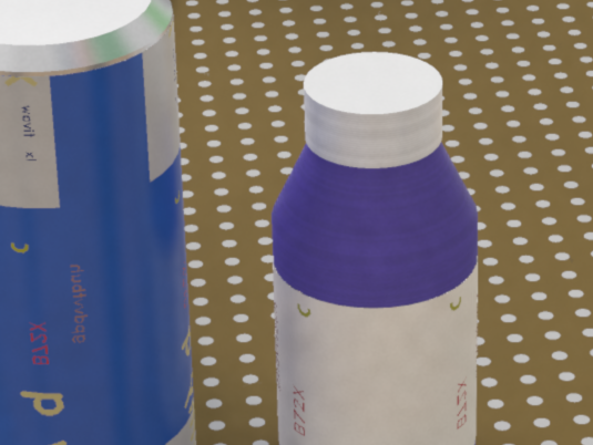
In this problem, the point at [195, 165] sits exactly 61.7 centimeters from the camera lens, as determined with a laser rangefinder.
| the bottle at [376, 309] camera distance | 46.3 centimeters |
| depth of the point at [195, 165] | 61.7 centimeters |
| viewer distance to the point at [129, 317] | 45.3 centimeters |
